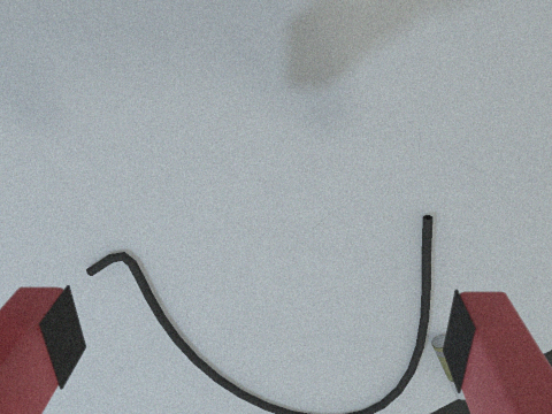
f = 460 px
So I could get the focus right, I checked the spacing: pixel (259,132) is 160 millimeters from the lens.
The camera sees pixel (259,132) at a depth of 160 millimeters.
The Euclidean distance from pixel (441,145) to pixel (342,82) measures 41 millimeters.
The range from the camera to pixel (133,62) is 153 millimeters.
